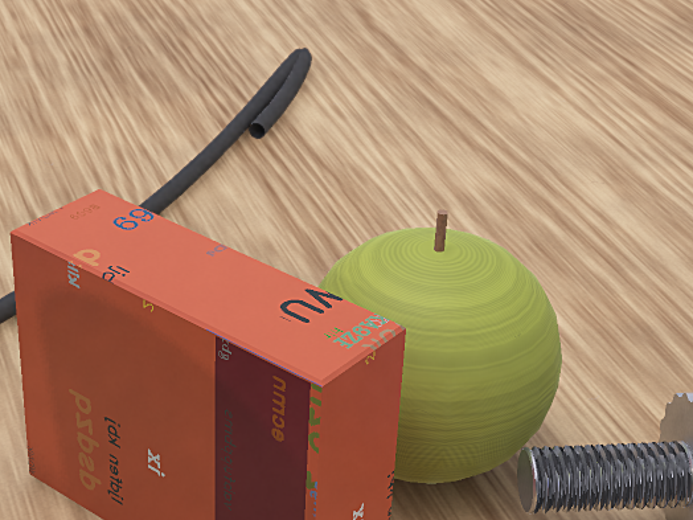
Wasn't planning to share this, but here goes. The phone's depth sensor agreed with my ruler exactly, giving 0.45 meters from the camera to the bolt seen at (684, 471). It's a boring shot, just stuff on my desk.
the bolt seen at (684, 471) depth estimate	0.45 meters
